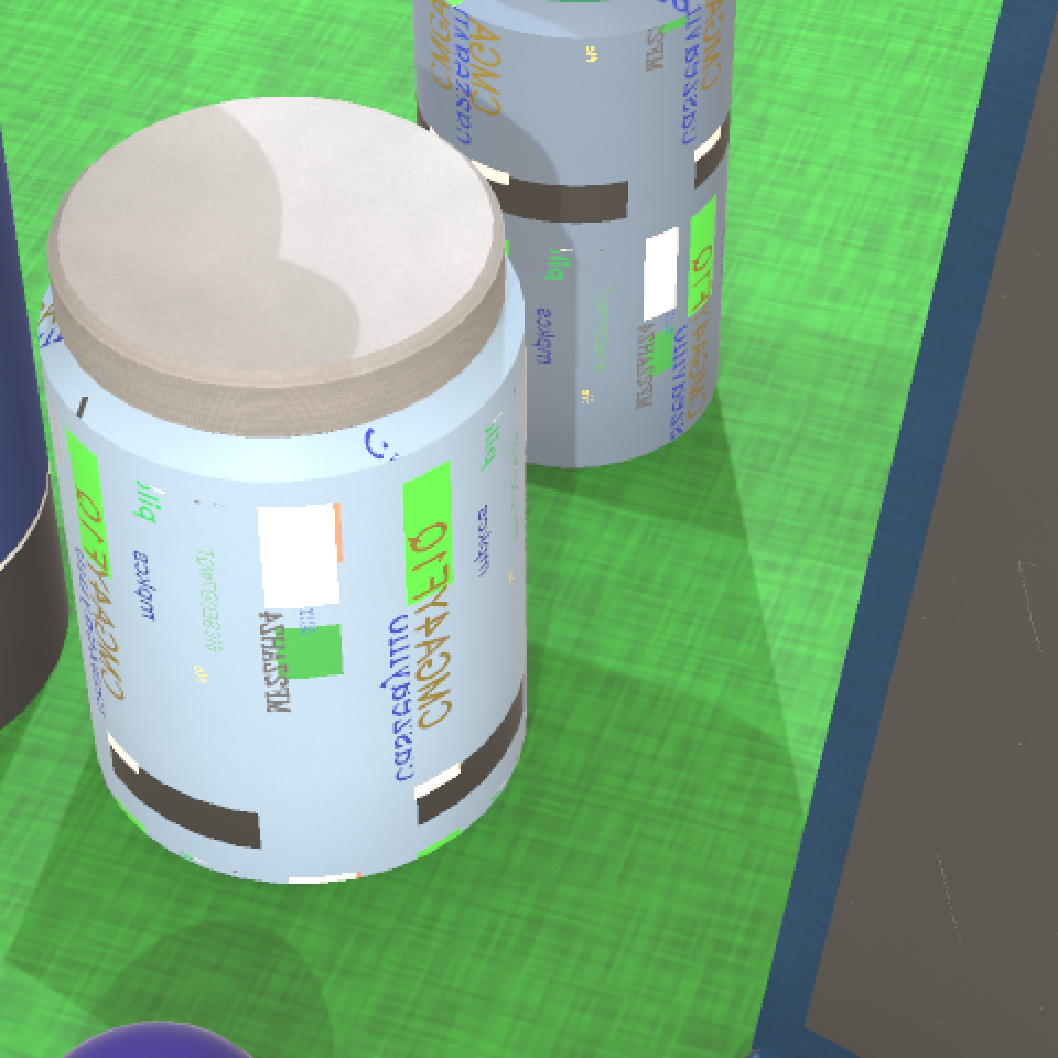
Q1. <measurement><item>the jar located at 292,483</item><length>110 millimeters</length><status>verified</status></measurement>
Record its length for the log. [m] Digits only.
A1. 0.11

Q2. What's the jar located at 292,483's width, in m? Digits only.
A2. 0.062

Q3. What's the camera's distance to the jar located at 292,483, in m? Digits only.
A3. 0.407

